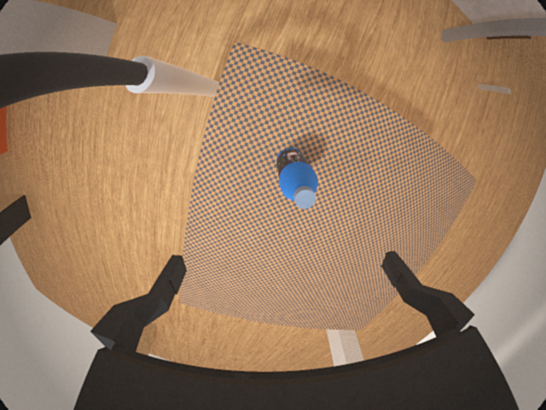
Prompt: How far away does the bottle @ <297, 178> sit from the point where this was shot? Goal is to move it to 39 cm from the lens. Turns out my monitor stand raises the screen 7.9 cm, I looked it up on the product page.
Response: Approximately 31.6 cm.

